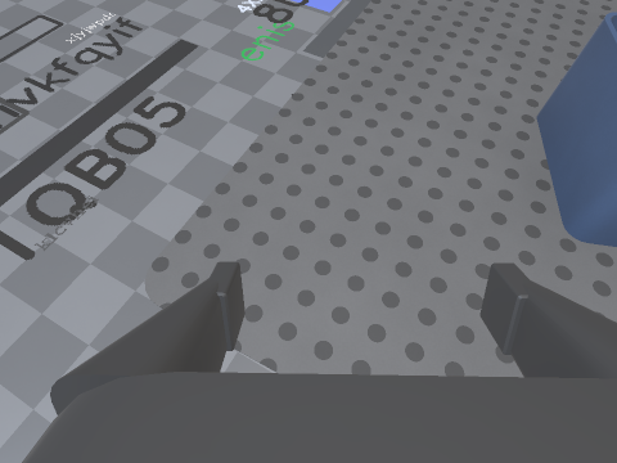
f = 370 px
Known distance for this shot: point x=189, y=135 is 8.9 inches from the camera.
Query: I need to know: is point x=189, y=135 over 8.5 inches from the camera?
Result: yes
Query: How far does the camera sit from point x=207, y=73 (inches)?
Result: around 10.2 inches
